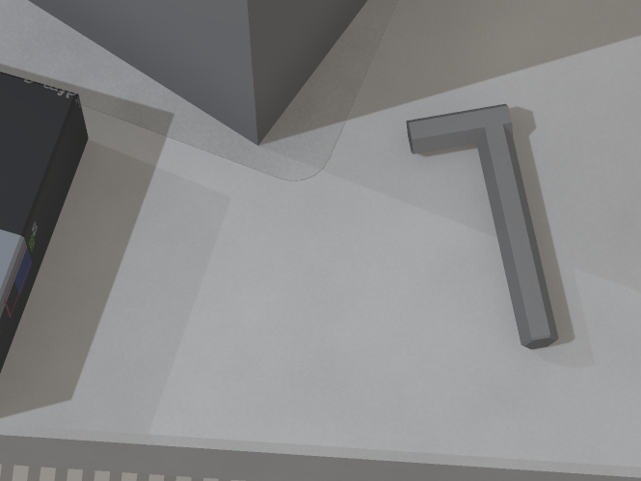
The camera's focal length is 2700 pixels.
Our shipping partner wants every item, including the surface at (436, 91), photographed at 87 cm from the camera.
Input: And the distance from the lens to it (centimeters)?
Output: 68 cm
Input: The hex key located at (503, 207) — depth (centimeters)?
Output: 66 cm
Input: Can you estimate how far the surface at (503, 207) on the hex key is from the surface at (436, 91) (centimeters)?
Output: 4 cm
